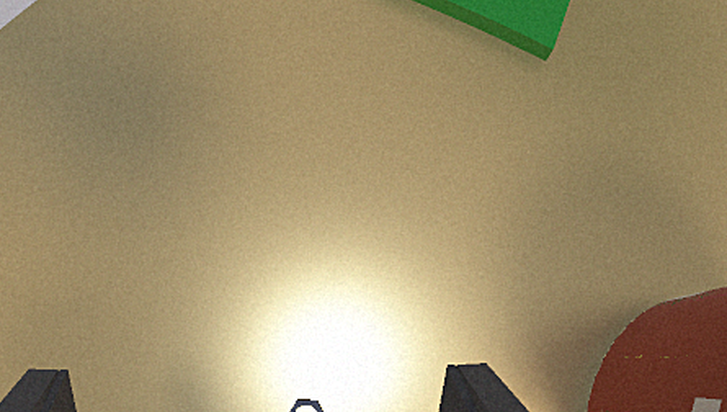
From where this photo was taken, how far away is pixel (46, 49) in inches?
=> 7.3 inches.
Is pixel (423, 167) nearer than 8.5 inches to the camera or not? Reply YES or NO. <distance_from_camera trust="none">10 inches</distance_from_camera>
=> YES.
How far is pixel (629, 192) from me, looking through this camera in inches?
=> 7.1 inches.
